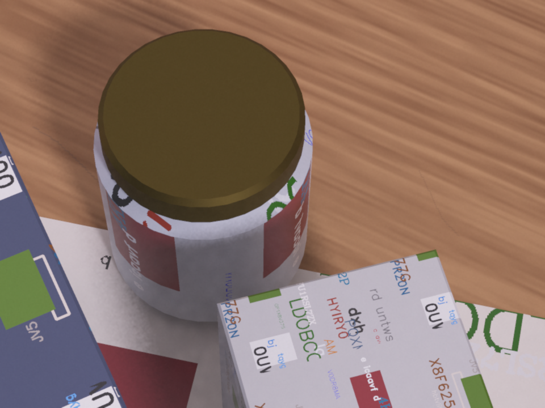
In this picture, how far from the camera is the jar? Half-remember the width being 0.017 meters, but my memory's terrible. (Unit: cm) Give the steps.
Actual size ~ 7.3 cm
Endpoints: (97, 175), (310, 175)
Size in the image = 310 - 97 = 213 px
Focal length ~ 1520 px
Depth = focal length * actual size / size in the image = 1520 * 7.3 / 213 = 52.1 cm
